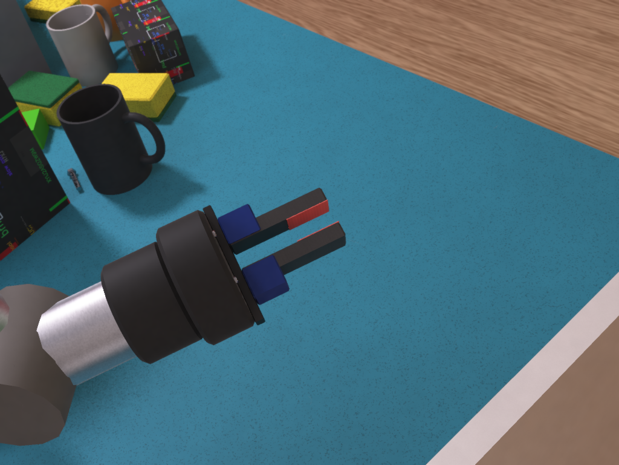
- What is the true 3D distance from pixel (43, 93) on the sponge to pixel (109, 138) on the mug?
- Approx. 22.7cm.
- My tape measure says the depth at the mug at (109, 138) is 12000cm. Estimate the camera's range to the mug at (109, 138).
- That 12000cm doesn't fit this picture. I'd estimate 81.8cm.
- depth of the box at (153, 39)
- Approx. 96.3cm.
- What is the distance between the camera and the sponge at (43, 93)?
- Approx. 98.7cm.
